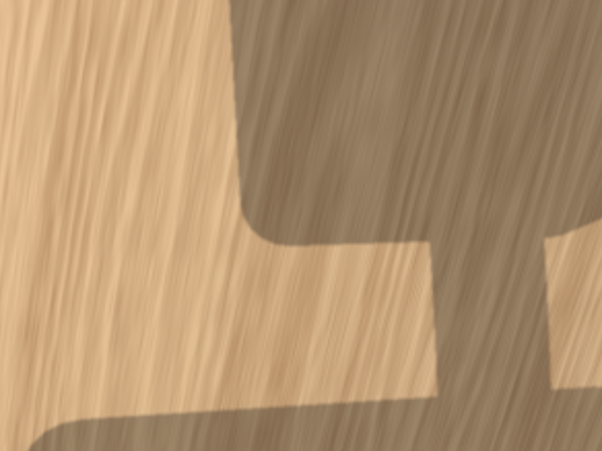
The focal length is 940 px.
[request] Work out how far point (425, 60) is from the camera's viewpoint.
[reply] Looks like 18.5 cm.
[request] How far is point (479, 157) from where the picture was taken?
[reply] Maybe 19.7 cm.
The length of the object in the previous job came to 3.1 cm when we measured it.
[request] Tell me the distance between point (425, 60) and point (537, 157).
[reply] Around 3.5 cm.
